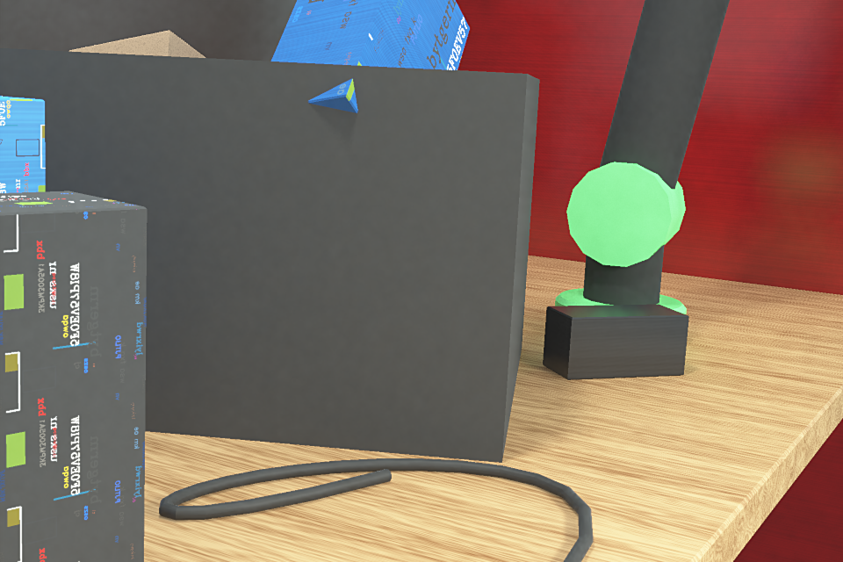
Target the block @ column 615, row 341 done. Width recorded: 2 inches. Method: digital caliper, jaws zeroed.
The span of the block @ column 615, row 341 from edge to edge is 2 inches.
